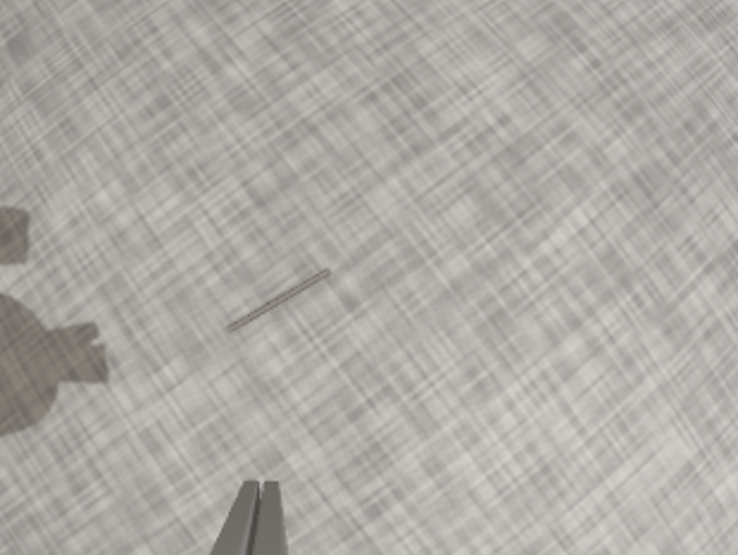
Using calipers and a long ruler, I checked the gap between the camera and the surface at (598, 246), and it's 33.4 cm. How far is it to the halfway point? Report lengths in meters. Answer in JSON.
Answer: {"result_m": 0.167}
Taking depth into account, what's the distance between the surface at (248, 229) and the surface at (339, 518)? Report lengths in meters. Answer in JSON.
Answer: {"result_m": 0.163}
